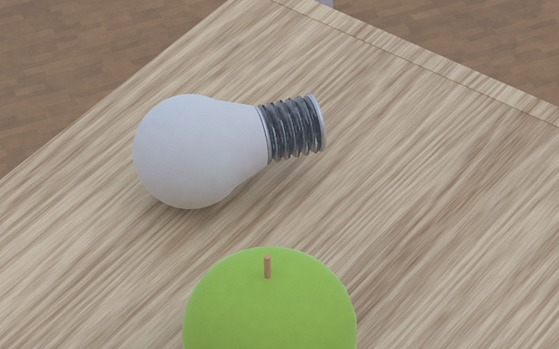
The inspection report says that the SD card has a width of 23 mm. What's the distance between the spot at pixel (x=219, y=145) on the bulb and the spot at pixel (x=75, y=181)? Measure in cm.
7.7 cm
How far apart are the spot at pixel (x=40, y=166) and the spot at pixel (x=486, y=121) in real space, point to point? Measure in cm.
19.6 cm
